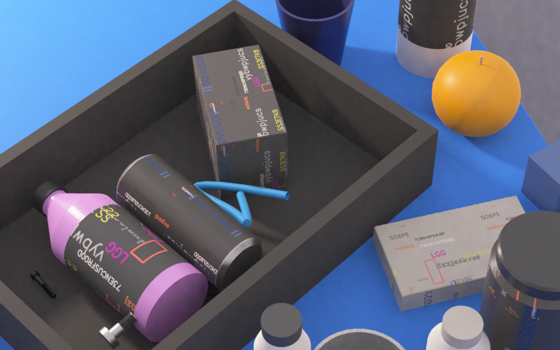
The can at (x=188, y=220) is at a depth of 93.5 cm.
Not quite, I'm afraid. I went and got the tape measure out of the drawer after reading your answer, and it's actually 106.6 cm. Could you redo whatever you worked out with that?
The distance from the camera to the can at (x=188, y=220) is 106.6 cm.
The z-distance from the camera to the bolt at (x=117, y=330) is 102.6 cm.
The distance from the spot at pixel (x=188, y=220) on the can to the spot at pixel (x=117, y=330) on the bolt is 12.2 cm.
